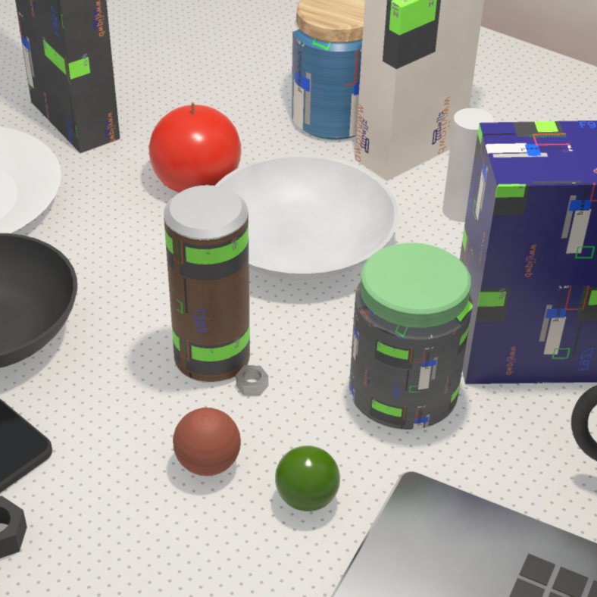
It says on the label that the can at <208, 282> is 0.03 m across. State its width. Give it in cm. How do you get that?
Real size = 3.0 cm (given)
So the width is 3.0 cm.
